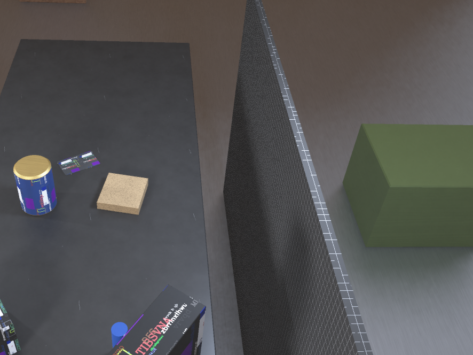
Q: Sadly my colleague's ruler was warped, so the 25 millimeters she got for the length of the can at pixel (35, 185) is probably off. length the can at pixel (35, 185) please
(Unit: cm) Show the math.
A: Depth ≈ 113.4 cm
Endpoints: (29, 155), (41, 214)
Size in pixels = √((41 − 29)² + (214 − 155)²) = 60 px
Focal length ≈ 550 px
Physical size = depth × size in pixels ÷ focal length = 113.4 × 60 ÷ 550 = 12.4 cm
